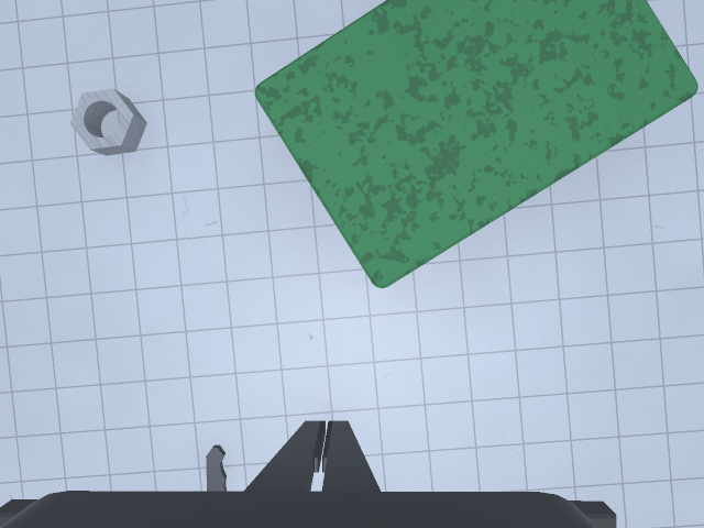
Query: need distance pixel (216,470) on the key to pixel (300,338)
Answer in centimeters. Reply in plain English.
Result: Taking depth into account, pixel (216,470) on the key and pixel (300,338) are 5.6 centimeters apart.
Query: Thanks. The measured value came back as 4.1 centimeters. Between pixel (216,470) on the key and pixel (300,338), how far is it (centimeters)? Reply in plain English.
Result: As the crow flies, pixel (216,470) on the key to pixel (300,338) is 4.1 centimeters.
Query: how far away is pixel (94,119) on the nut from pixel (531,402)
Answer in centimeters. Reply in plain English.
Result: The direct distance between pixel (94,119) on the nut and pixel (531,402) works out to 13.5 centimeters.
